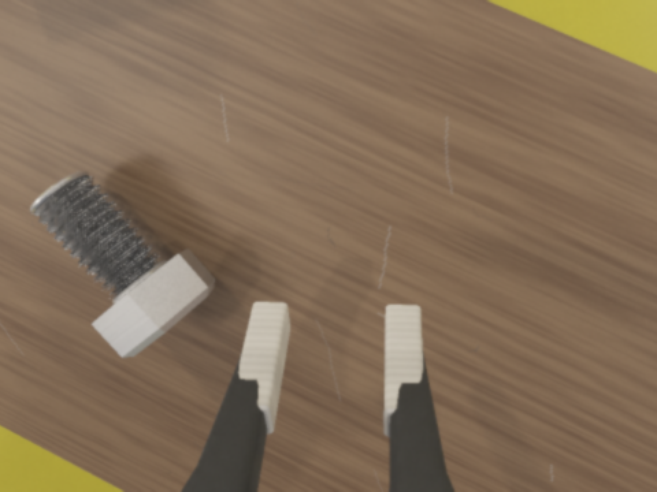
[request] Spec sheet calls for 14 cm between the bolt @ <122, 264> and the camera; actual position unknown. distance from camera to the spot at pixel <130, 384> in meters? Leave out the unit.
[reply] 0.23
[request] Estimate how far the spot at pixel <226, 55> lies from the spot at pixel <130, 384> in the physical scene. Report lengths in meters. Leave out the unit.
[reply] 0.127
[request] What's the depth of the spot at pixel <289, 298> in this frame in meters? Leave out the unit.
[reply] 0.192
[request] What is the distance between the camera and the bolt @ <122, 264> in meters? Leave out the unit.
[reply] 0.182
